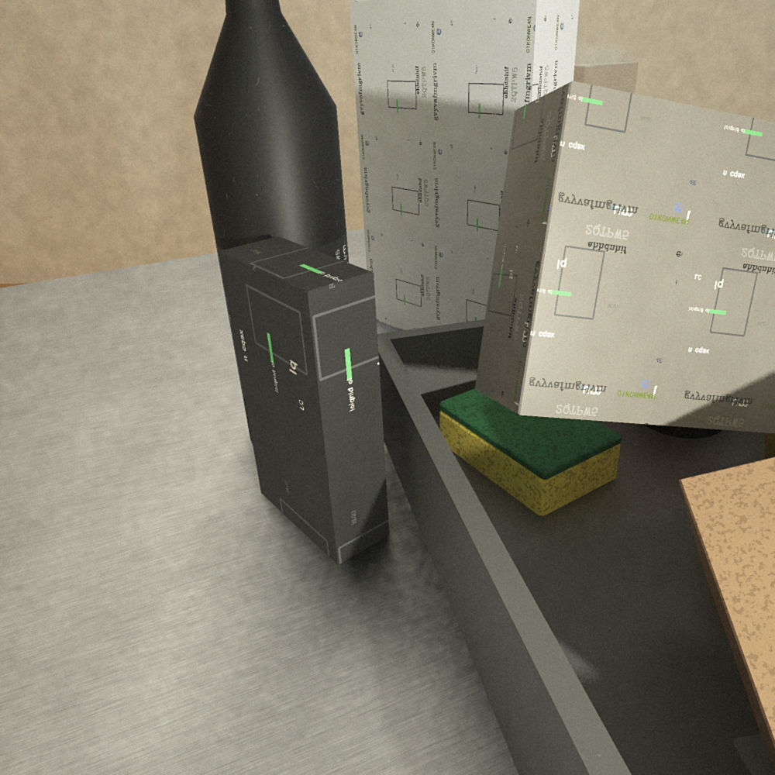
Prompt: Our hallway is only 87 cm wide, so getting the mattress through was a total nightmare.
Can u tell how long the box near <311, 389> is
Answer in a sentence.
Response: The overall length of the box near <311, 389> works out to 18.6 cm.

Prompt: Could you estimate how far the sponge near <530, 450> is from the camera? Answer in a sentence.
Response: Seen from the camera, the sponge near <530, 450> lies at a depth of 41.9 cm.

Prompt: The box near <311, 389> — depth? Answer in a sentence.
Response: Measured from the camera, the box near <311, 389> is 34 cm away.

